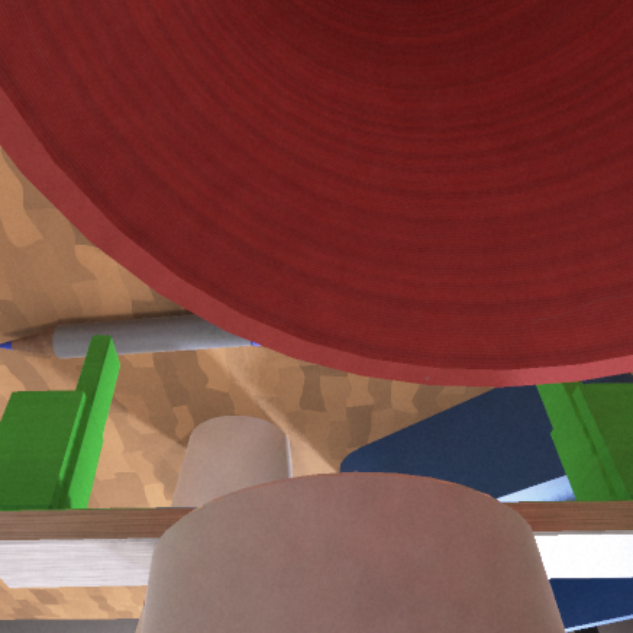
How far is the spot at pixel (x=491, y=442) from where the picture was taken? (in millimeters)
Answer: 241 mm
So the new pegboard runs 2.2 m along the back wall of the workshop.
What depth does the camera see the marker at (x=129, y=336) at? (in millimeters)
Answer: 210 mm
